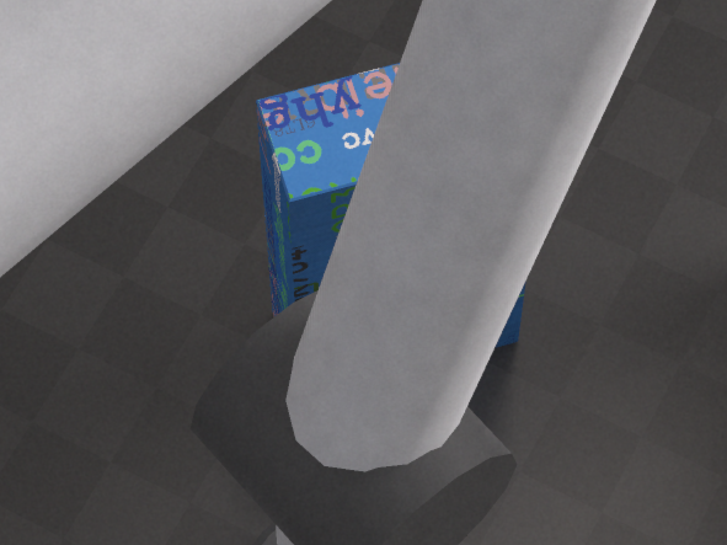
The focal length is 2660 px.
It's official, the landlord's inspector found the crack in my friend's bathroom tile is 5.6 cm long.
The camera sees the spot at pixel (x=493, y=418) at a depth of 107.5 cm.
